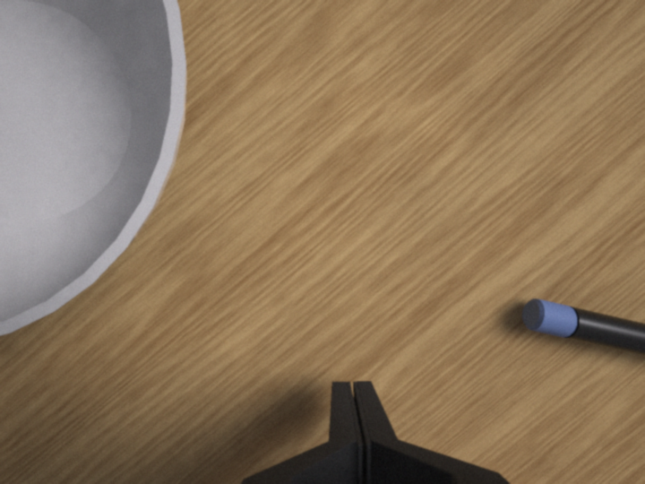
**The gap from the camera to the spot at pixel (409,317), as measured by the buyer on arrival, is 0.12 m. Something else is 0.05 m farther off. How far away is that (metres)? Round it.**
That would be 0.17 m.

